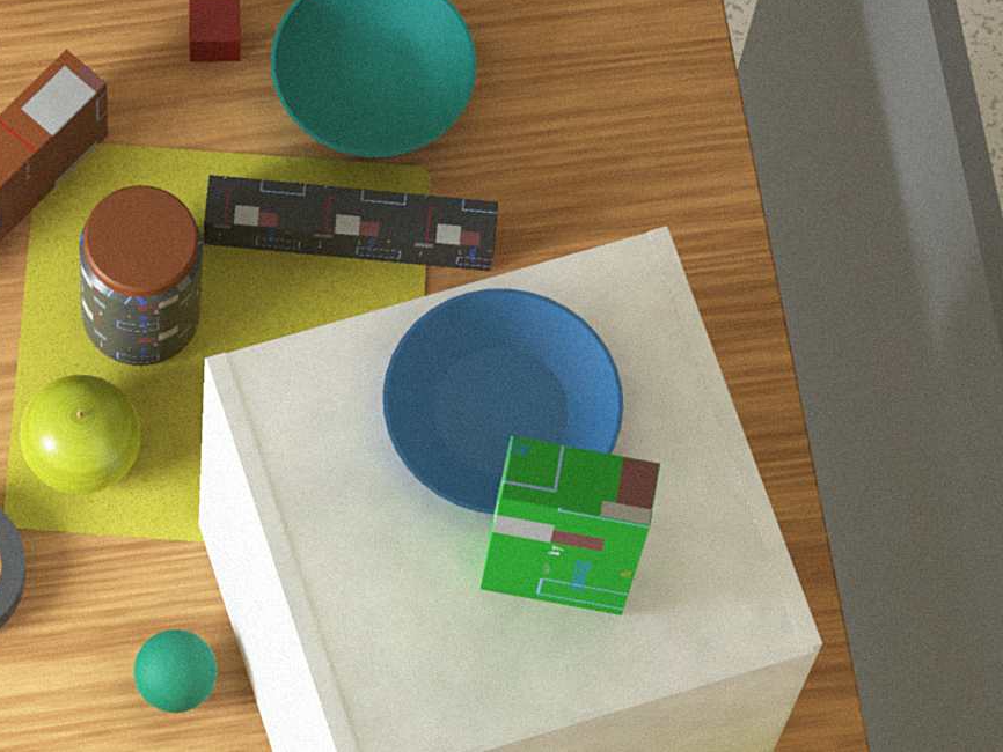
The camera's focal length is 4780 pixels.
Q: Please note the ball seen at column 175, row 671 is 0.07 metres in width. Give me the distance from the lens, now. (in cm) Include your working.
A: True span = 7.0 cm (your figure)
Edge pixels: (146, 700), (204, 642)
Span in pixels = sqrt((204 - 146)**2 + (700 - 642)**2) = 82 px
Depth = focal length * true span / span in pixels = 4780 * 7.0 / 82 = 408.0 cm
